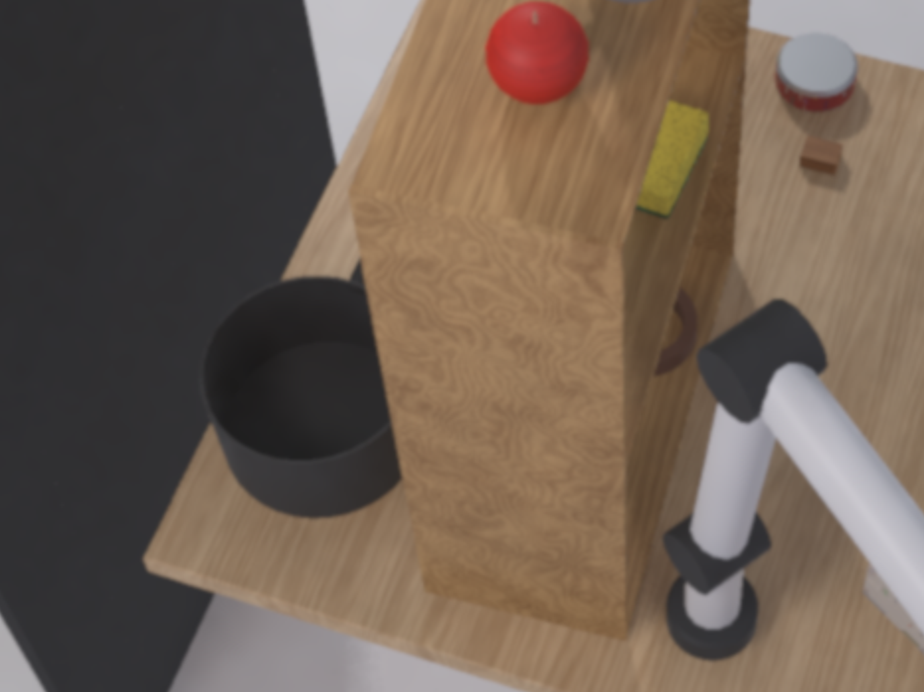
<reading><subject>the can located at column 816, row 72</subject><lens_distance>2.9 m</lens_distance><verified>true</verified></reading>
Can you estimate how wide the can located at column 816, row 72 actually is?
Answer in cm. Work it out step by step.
Depth: about 290.0 cm (given)
Edges: (776, 73), (855, 73)
Apparent size = 855 - 776 = 79 px
Focal length: about 2190 px
Real size = depth * apparent size / focal length = 290.0 * 79 / 2190 = 10.5 cm
